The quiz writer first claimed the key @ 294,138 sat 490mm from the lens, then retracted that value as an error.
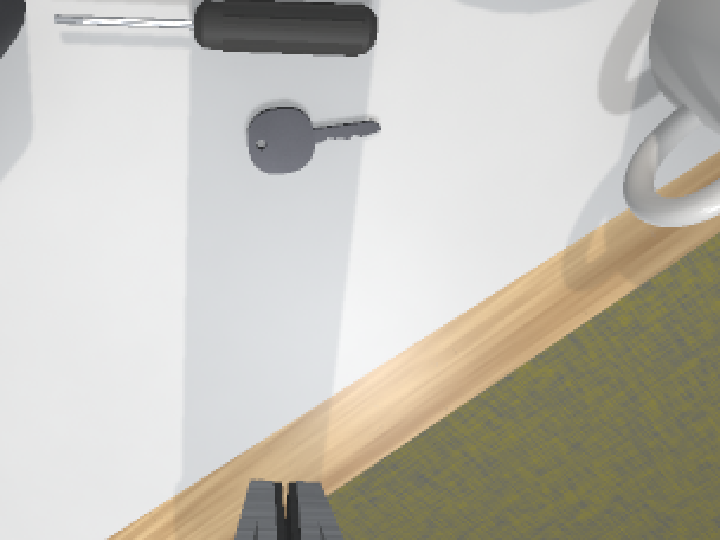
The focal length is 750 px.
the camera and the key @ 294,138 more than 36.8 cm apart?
no
